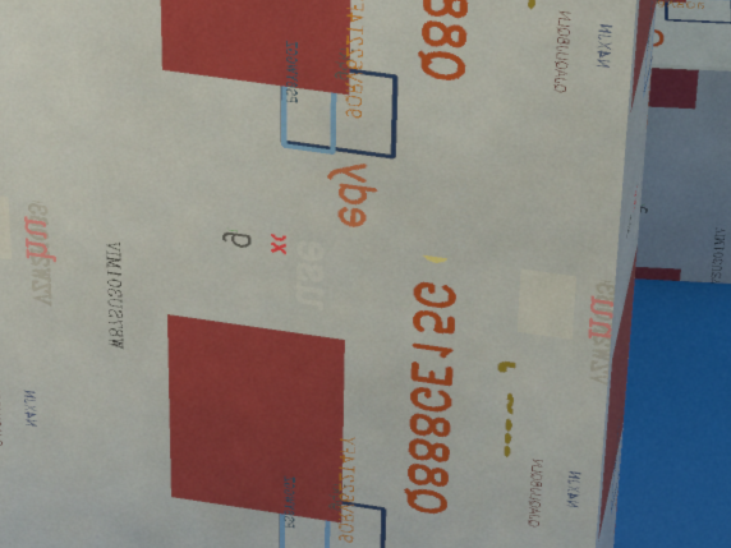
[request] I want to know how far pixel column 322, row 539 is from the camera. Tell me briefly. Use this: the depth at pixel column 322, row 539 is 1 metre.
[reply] Using the given value, 1 metre.
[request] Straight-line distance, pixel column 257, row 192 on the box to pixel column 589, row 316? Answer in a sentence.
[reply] It comes to 0.083 metres.
